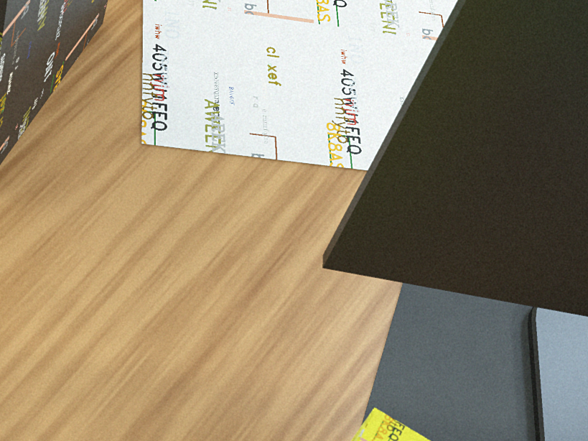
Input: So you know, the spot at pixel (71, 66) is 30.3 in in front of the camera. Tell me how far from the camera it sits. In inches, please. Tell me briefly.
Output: From what you told me, 30.3 in.
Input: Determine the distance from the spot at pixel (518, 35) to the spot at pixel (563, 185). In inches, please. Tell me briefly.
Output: 3.6 in
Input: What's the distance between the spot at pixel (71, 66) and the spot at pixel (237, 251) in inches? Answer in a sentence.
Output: I get 5.8 in.
